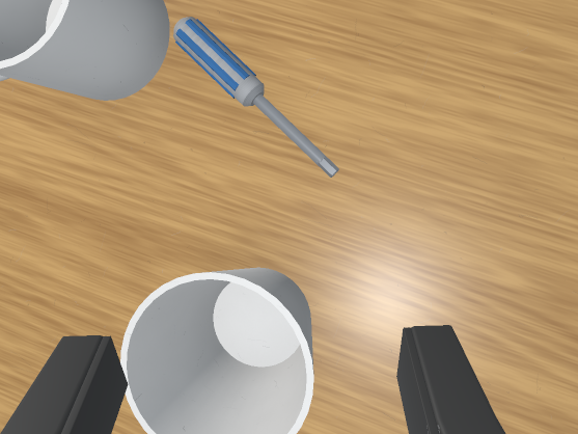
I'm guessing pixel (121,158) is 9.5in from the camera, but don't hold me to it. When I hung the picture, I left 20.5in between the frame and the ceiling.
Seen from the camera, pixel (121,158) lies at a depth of 11.4in.
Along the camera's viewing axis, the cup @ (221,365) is 10.7in out.
